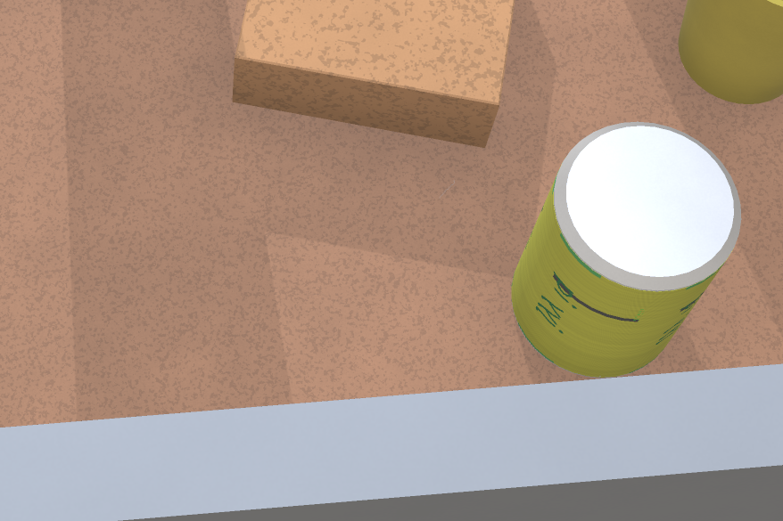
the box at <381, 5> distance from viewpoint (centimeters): 81.6
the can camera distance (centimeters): 69.1
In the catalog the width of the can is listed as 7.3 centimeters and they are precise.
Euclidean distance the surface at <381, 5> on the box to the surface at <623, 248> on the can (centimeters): 18.4
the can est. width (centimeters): 7.3
